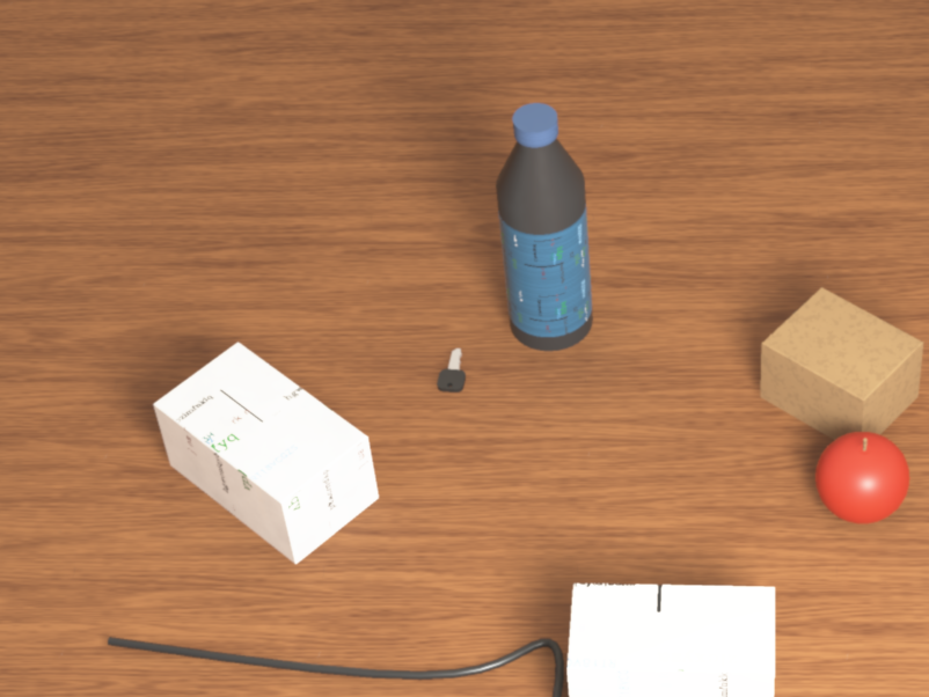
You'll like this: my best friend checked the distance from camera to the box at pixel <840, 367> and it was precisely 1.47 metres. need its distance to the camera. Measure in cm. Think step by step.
Distance from the camera = 147.0 cm (from the question)
No estimate is needed, so the answer is 147.0 cm.
